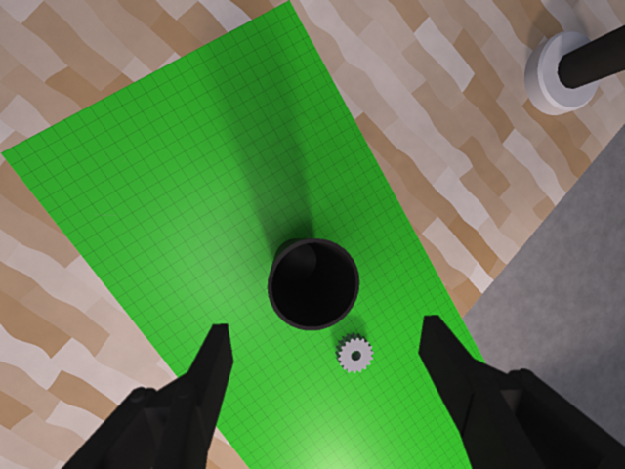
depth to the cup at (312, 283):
29.5 centimetres.
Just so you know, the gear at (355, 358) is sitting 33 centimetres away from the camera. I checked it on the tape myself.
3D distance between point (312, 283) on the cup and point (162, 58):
26.3 centimetres.
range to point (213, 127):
29 centimetres.
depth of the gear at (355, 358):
33 centimetres.
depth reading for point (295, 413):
33.3 centimetres.
